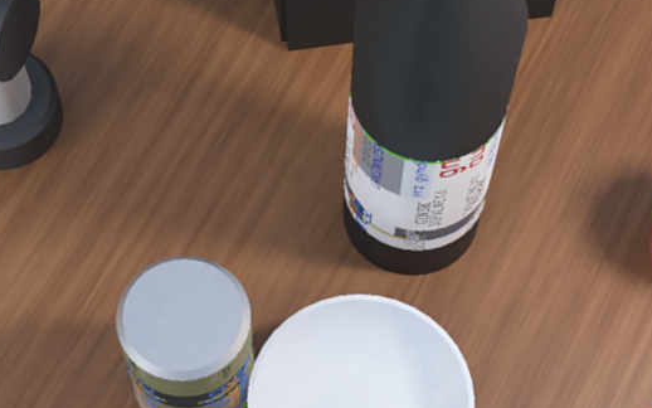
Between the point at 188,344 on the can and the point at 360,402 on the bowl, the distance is 14.4 cm.
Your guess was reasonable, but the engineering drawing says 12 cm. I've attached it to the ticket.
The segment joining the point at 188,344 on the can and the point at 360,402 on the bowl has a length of 12 cm.
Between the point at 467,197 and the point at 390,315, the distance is 7.4 cm.
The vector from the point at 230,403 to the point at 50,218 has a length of 15.6 cm.
